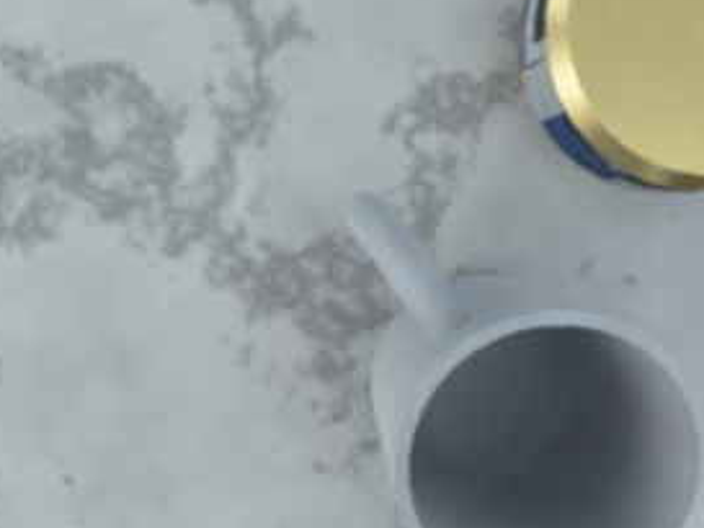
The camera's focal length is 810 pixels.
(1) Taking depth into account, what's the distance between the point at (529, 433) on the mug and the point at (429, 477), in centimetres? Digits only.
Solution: 3.6
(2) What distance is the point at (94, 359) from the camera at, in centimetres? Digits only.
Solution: 24.7
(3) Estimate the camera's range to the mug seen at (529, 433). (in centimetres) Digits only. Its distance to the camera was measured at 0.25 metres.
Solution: 25
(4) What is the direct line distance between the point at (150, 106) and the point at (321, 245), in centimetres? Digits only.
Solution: 6.5
